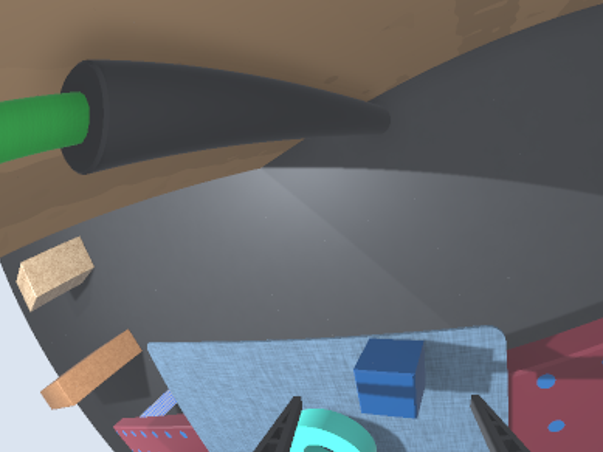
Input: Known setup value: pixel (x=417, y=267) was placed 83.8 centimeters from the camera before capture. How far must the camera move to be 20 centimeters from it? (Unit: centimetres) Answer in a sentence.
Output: It works out to 63.8 centimeters.
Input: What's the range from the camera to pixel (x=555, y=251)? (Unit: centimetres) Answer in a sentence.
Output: Pixel (x=555, y=251) sits 66.2 centimeters from the camera.
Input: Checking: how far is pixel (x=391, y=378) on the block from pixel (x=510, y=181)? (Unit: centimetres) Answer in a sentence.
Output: Measured point to point, pixel (x=391, y=378) on the block and pixel (x=510, y=181) are 73 centimeters apart.
